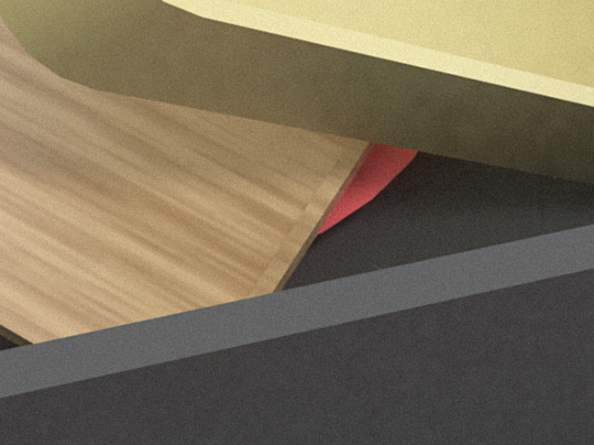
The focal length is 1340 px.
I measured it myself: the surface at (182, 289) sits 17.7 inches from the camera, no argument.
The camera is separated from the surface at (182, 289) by 17.7 inches.
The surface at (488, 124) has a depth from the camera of 16.4 inches.
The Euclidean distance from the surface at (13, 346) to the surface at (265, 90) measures 5.8 inches.
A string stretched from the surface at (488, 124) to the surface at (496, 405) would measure 3.5 inches.
